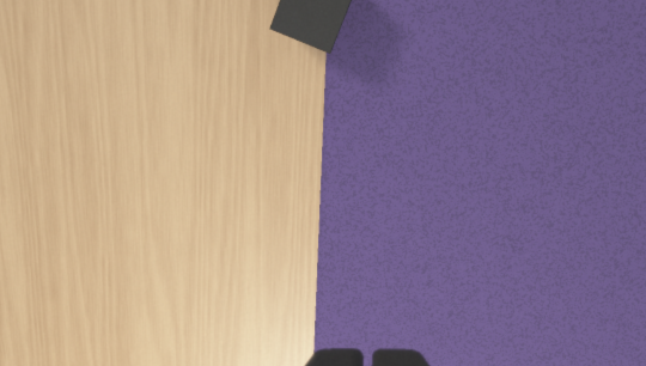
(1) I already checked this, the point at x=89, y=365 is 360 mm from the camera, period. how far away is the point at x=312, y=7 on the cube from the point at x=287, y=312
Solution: 137 mm
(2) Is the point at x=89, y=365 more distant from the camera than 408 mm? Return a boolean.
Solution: false
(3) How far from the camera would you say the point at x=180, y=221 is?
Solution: 332 mm
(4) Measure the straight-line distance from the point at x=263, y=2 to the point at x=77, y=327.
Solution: 165 mm
